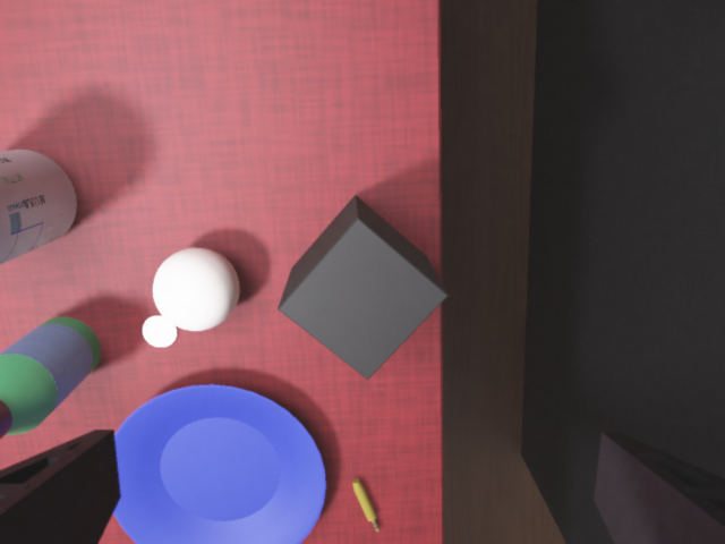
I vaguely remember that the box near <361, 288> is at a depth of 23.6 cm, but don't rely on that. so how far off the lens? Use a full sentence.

The camera sees the box near <361, 288> at a depth of 32.7 cm.

